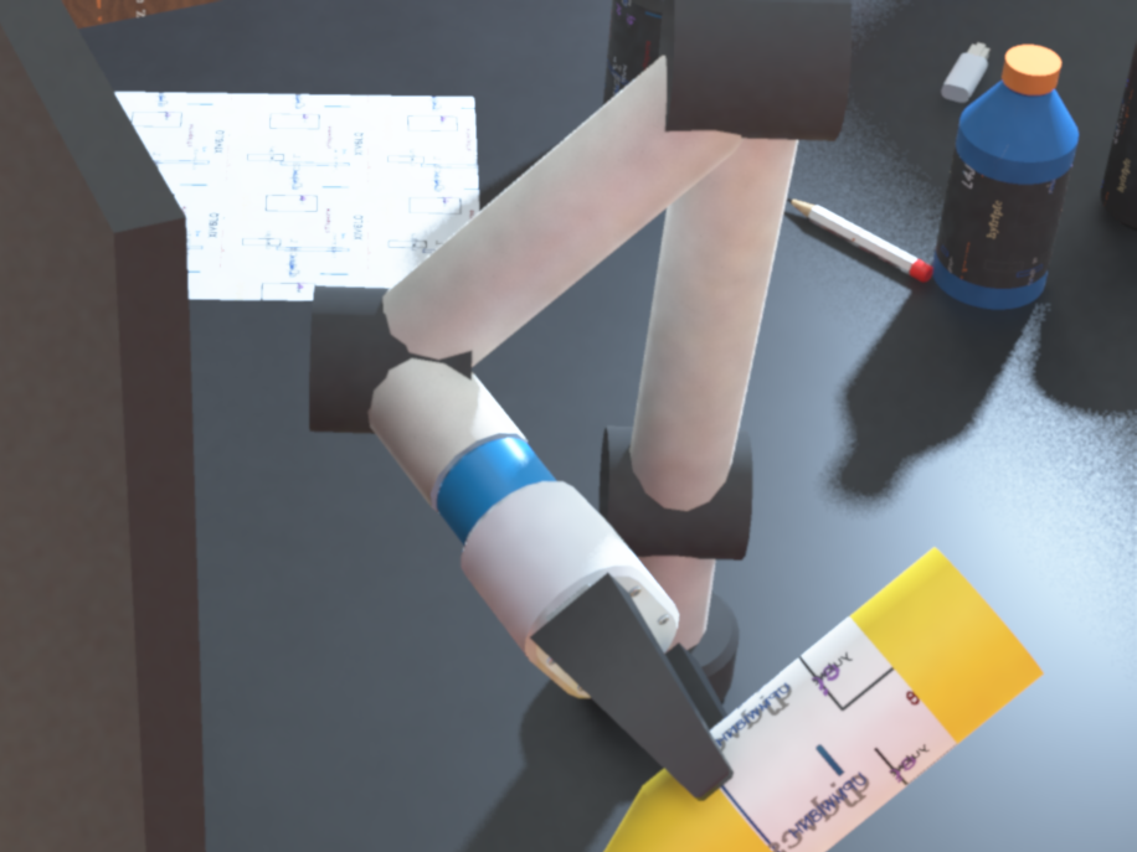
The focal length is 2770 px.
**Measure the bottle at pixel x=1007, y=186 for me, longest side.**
About 0.16 meters

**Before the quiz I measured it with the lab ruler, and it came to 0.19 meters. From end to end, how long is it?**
0.19 meters

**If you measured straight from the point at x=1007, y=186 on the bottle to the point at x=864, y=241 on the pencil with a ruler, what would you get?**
About 0.14 meters

